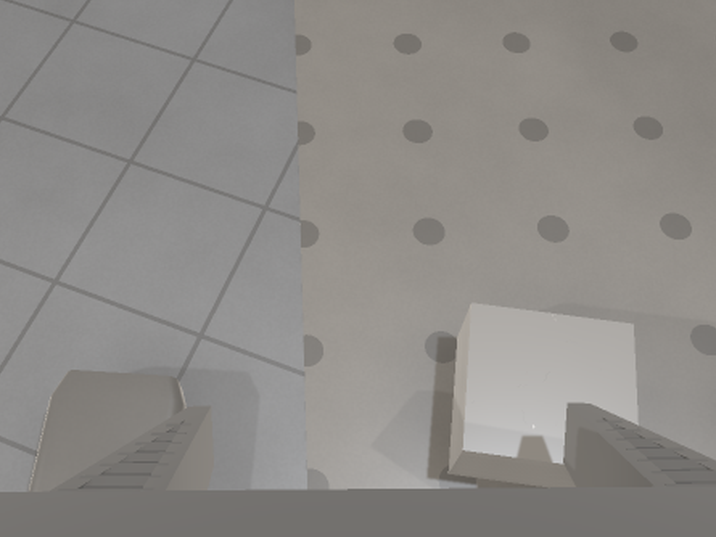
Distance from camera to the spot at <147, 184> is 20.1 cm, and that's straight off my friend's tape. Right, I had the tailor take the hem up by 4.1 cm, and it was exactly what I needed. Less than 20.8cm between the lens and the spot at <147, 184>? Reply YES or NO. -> YES
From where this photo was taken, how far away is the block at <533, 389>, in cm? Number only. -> 16
